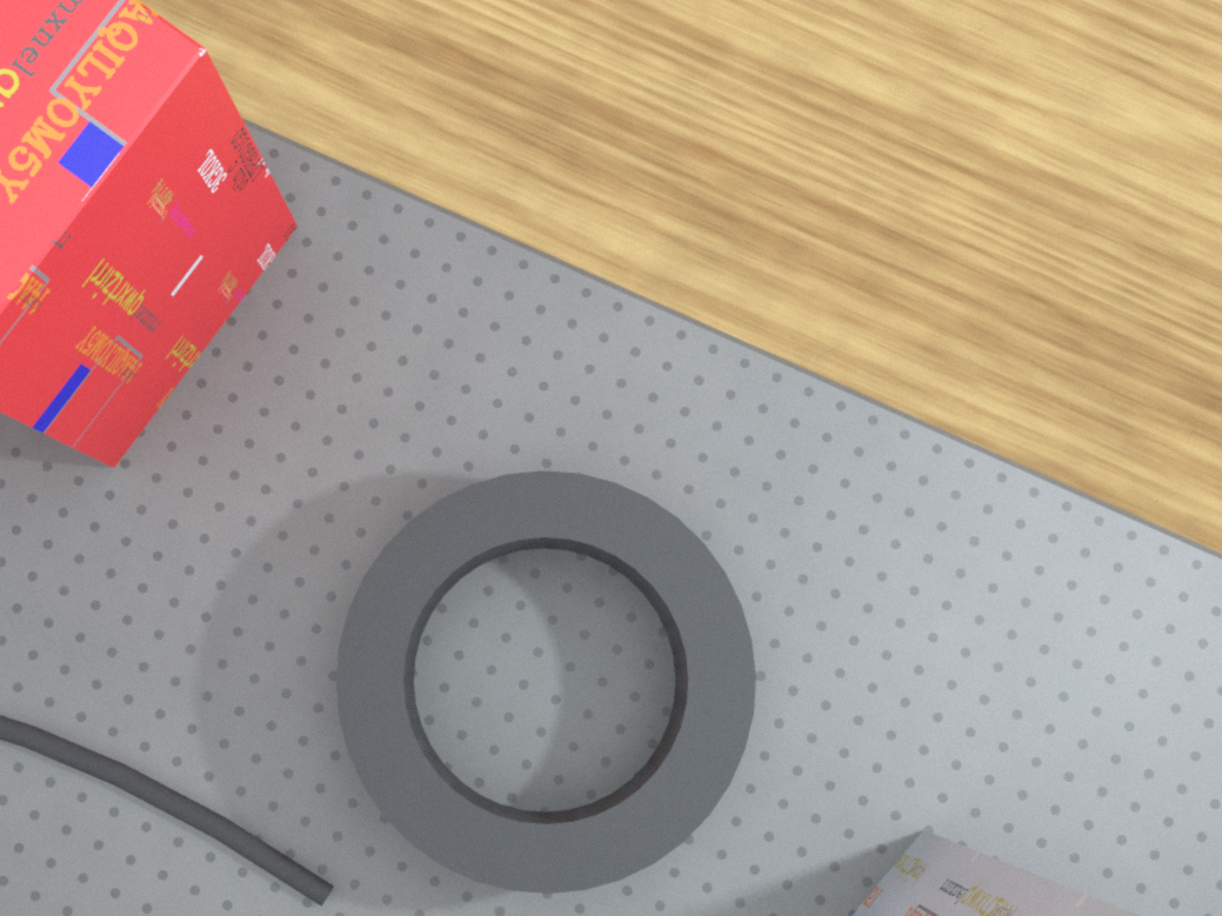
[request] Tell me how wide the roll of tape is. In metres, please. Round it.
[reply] 0.11 m.
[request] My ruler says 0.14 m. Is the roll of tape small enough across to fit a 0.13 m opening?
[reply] No.
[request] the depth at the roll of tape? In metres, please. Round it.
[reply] 0.66 m.
